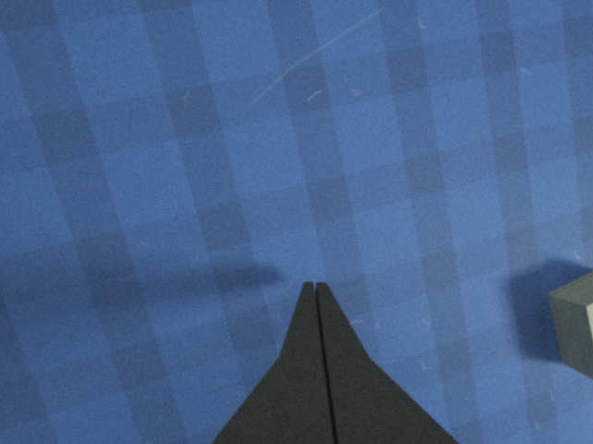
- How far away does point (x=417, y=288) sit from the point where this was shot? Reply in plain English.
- Somewhere near 11.7 centimetres.
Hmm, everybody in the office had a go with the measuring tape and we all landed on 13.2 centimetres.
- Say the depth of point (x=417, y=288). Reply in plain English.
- That's 13.2 centimetres.
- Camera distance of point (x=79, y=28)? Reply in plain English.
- Depth: 9.7 centimetres.
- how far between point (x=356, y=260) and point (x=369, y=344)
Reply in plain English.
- It comes to 3.2 centimetres.
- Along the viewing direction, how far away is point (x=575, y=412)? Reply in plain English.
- That's 15.8 centimetres.
